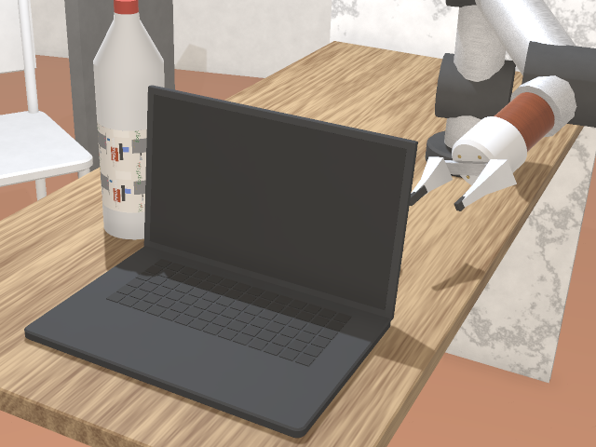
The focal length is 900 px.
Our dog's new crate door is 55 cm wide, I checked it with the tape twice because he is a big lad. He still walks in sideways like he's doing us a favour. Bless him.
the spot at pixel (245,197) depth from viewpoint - 107 cm
